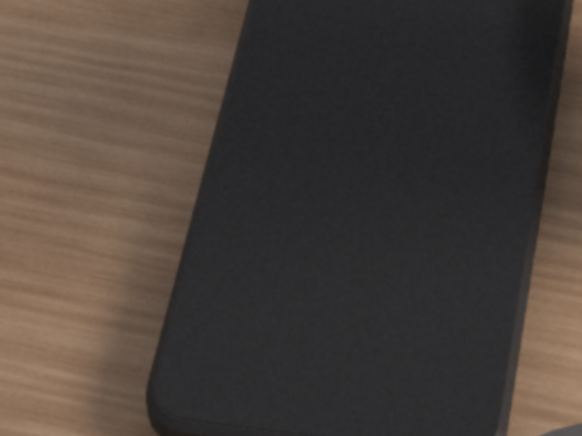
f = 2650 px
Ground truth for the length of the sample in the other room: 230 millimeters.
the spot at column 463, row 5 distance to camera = 583 millimeters.
